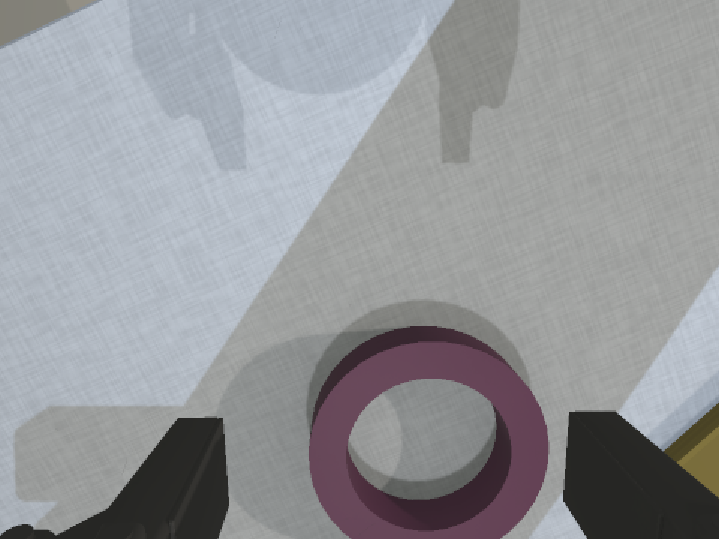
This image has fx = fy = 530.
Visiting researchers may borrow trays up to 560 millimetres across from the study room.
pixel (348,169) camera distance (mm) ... 244
